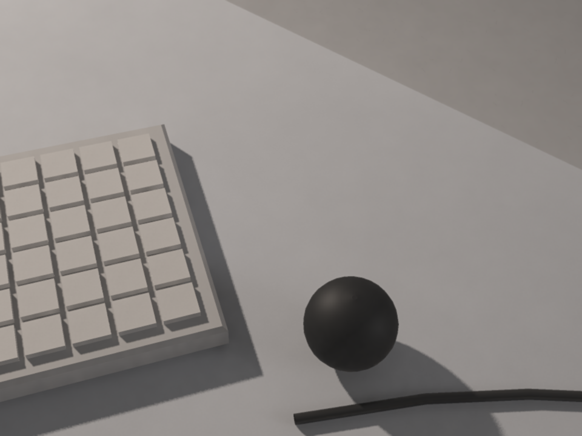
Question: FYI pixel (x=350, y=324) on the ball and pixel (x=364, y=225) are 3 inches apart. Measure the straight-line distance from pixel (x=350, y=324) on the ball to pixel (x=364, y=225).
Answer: 3 inches.

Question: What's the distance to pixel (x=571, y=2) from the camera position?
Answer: Around 64.5 inches.

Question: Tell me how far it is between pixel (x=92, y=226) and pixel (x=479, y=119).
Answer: Around 46.4 inches.

